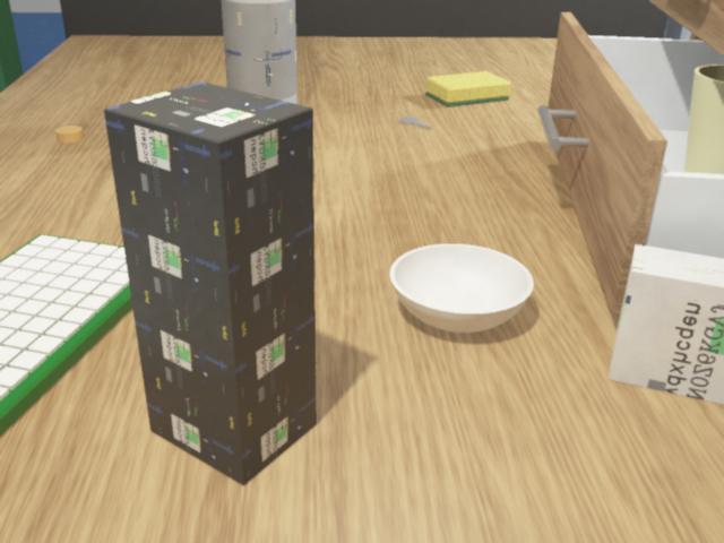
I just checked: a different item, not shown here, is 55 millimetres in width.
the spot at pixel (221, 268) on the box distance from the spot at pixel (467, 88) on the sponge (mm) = 780
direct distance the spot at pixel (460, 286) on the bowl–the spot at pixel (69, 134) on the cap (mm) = 545
